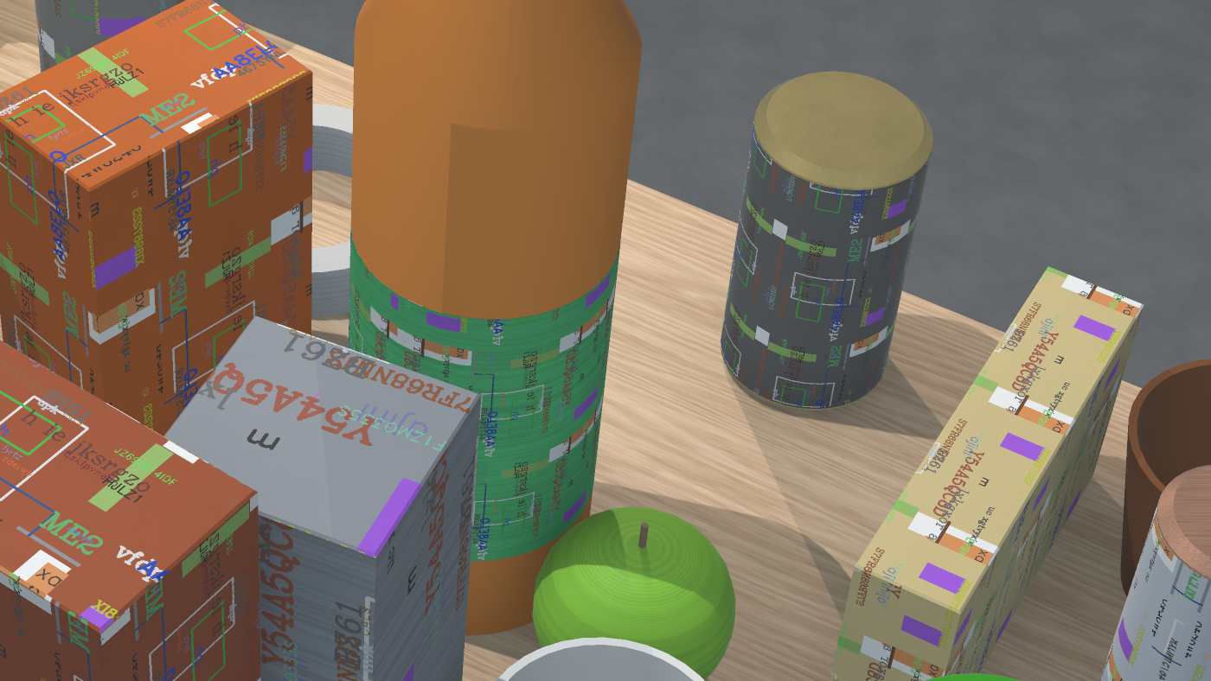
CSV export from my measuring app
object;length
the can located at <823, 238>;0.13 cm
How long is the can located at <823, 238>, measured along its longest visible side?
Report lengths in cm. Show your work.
0.13 cm can't be right, so I'll go by the picture.
Distance from the camera ≈ 101.9 cm
Endpoints: (793, 408), (854, 73)
Size in pixels = √((854 − 793)² + (408 − 73)²) = 341 px
Focal length ≈ 2690 px
True size = distance from the camera × size in pixels / focal length = 101.9 × 341 / 2690 = 12.9 cm
